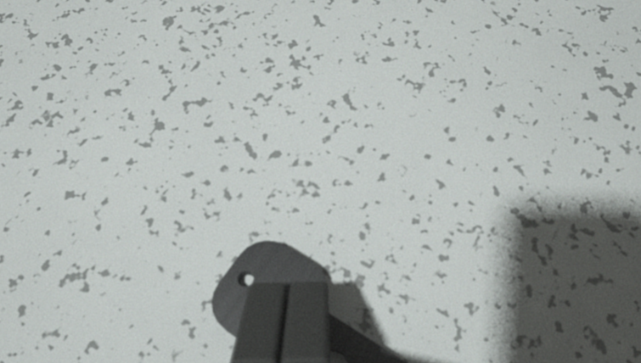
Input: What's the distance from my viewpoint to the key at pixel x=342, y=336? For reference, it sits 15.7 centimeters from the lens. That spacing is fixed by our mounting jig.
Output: 15.7 centimeters
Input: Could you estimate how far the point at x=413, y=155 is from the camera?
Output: 19 centimeters
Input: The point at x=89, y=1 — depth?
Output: 23 centimeters
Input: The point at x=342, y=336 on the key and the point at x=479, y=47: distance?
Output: 13 centimeters
